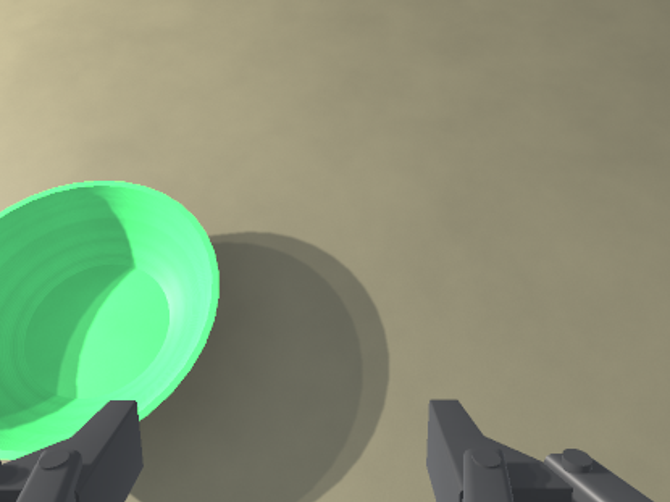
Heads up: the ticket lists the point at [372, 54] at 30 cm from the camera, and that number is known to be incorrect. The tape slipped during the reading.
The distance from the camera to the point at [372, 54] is 34.4 cm.
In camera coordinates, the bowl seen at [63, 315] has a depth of 24.6 cm.
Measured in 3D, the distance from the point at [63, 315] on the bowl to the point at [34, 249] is 3.6 cm.
